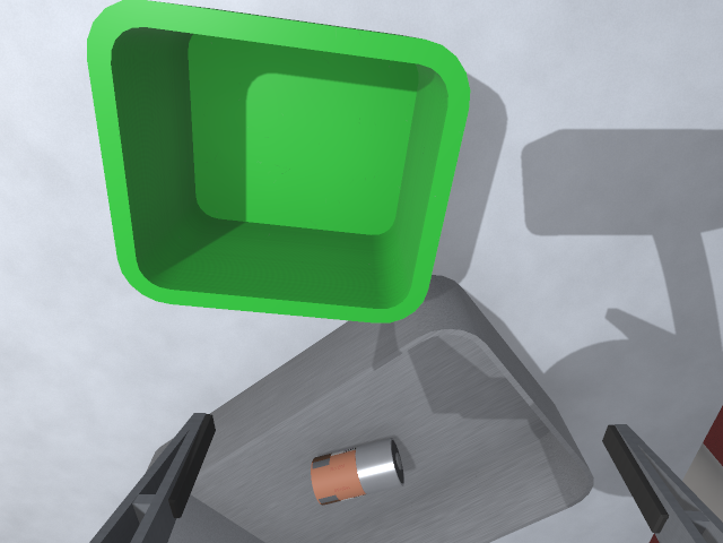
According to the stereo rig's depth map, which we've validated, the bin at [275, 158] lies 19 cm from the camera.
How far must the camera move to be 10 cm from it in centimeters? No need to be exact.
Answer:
9
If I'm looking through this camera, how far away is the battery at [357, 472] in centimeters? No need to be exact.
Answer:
25
